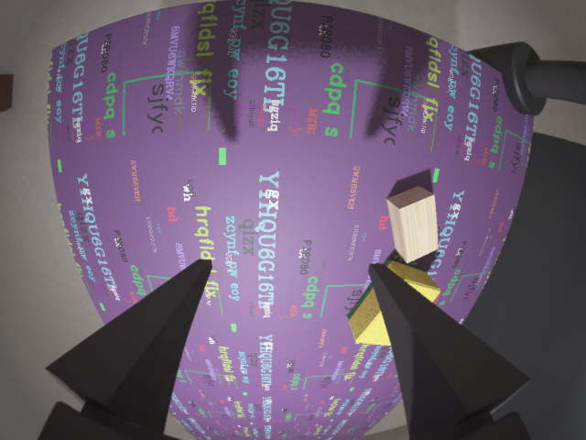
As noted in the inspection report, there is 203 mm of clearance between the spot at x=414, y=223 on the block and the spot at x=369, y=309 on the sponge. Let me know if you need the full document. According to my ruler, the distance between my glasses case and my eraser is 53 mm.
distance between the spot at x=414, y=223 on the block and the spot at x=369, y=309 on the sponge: 203 mm
